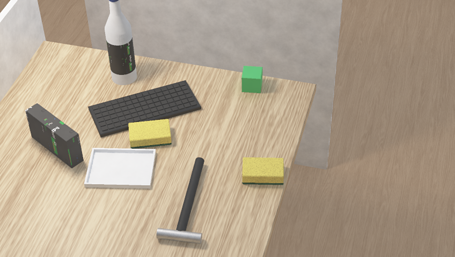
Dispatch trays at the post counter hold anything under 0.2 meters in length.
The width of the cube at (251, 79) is 0.06 meters.
